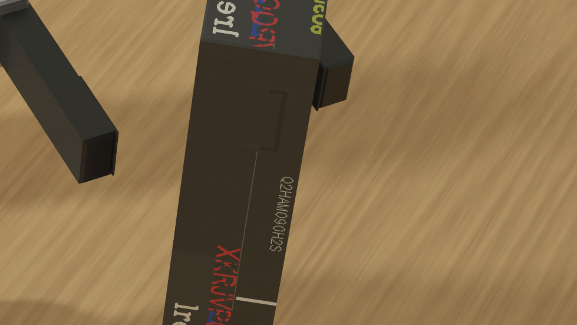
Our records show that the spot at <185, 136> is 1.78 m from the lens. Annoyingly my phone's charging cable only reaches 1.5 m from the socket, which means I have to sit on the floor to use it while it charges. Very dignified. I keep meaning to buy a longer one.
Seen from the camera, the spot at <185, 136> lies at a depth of 1.78 m.
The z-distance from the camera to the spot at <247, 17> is 0.98 m.
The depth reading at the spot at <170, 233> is 1.68 m.
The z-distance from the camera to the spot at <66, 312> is 1.62 m.
